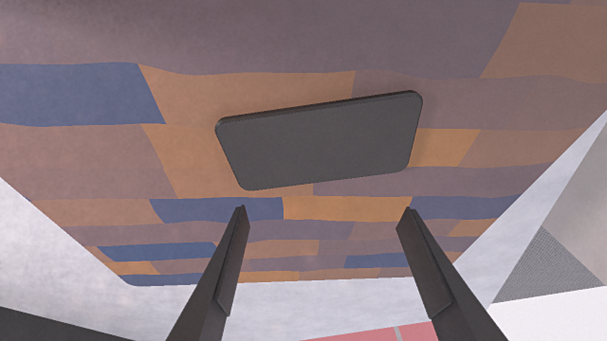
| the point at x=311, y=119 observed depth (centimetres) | 16 |
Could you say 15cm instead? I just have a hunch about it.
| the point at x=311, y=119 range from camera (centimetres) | 16 |
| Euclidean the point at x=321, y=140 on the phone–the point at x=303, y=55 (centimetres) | 6 |
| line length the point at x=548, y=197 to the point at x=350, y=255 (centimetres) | 24 |
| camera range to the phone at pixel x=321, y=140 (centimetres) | 17 |
